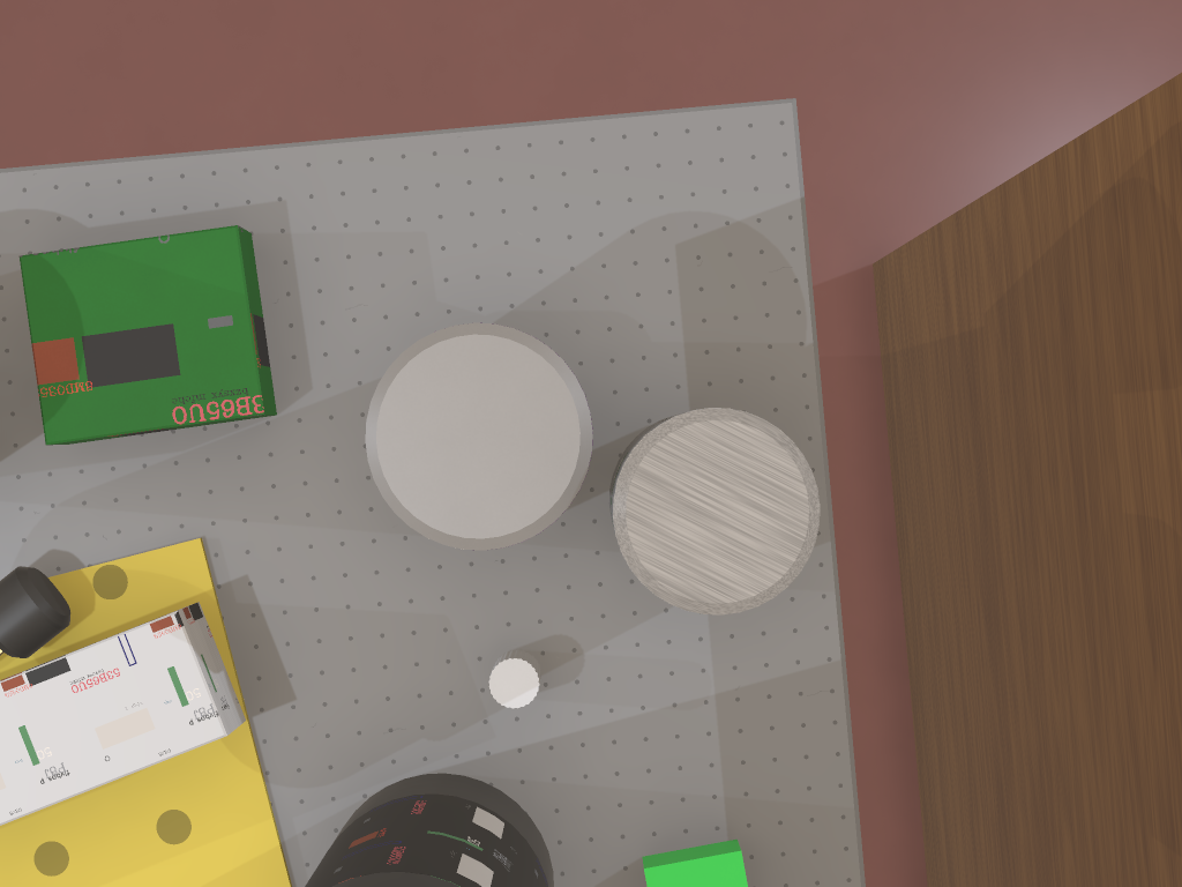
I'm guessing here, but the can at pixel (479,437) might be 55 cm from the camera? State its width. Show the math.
Depth: about 57.2 cm
Opposite edges: (377, 487), (580, 386)
Size in the image = sqrt((580 - 377)^2 + (487 - 386)^2) = 227 px
Focal length: about 1770 px
Physical size = depth * size in the image / focal length = 57.2 * 227 / 1770 = 7.3 cm
